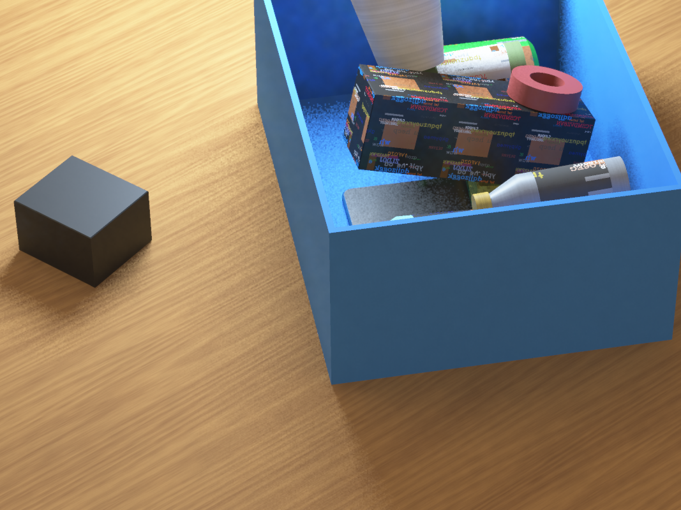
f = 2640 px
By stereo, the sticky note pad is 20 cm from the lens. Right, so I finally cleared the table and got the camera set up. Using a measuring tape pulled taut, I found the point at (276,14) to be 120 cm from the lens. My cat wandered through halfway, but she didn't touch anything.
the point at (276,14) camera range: 120 cm
